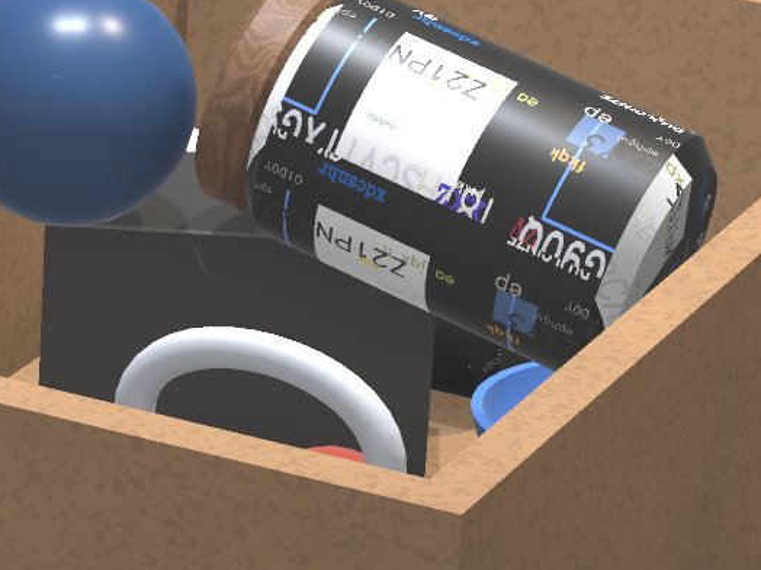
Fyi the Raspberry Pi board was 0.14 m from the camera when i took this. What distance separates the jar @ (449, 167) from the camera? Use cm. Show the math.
Actual span ≈ 6.9 cm
Edges: (397, 295), (509, 52)
Span in pixels = √((509 − 397)² + (295 − 52)²) = 268 px
Focal length ≈ 5170 px
Depth = focal length × actual span / span in pixels = 5170 × 6.9 / 268 = 133.1 cm
